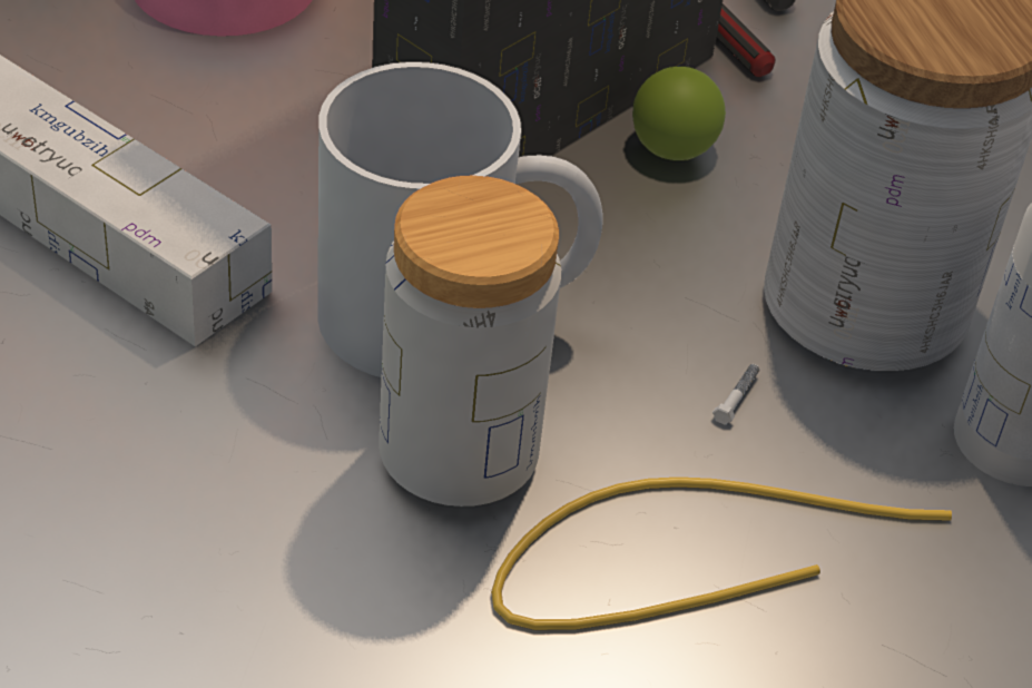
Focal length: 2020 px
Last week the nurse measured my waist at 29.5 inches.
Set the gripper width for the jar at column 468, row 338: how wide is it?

around 2.5 inches

